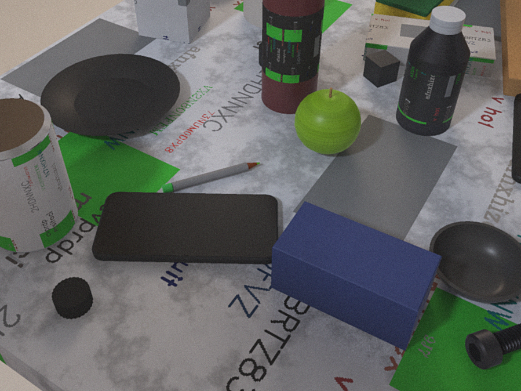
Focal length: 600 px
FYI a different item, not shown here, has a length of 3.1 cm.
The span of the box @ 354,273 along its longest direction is 11.1 cm.
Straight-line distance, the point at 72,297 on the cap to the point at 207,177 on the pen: 16.6 cm.
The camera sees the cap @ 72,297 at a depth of 44.7 cm.
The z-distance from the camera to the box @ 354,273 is 41.8 cm.
